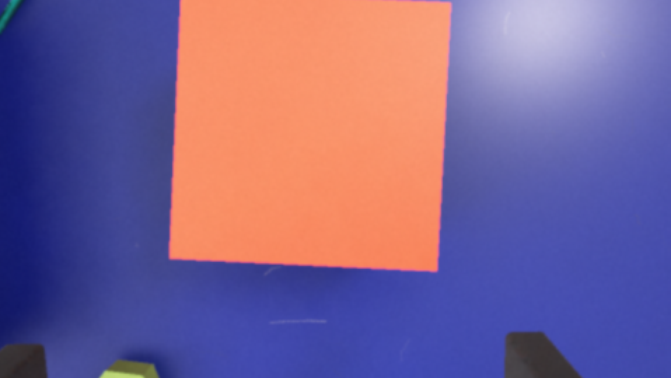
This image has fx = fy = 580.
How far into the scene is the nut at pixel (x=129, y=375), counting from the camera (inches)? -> Along the camera's viewing axis, the nut at pixel (x=129, y=375) is 6.8 inches out.
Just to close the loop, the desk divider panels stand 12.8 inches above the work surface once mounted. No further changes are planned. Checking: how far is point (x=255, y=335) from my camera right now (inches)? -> The distance between the lens and point (x=255, y=335) is 7.2 inches.
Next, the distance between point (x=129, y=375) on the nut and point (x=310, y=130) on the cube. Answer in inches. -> From point (x=129, y=375) on the nut to point (x=310, y=130) on the cube it is 3.9 inches.
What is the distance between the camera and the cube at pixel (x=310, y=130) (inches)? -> The distance between the lens and the cube at pixel (x=310, y=130) is 4.8 inches.
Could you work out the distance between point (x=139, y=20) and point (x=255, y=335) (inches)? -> The Euclidean distance from point (x=139, y=20) to point (x=255, y=335) measures 4.1 inches.
